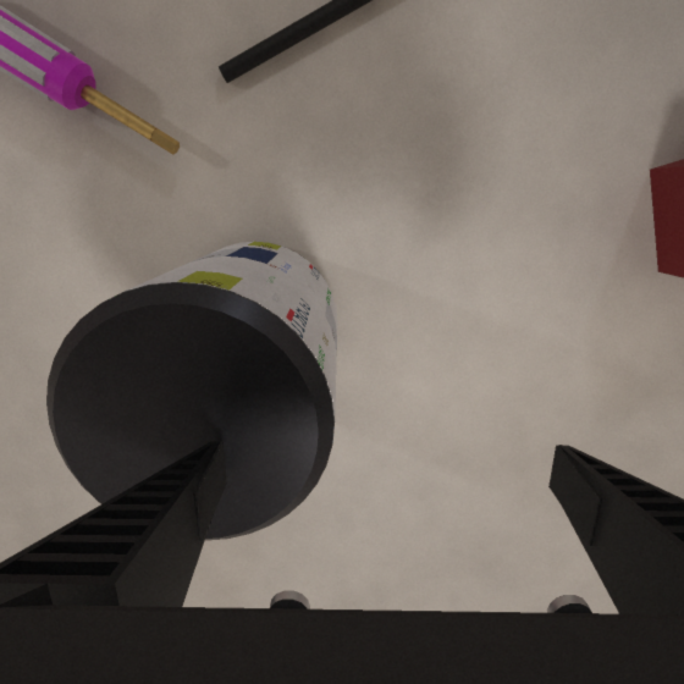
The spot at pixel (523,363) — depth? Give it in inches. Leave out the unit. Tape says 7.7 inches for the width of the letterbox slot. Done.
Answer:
8.9
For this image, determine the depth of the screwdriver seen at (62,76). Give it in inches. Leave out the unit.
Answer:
6.6
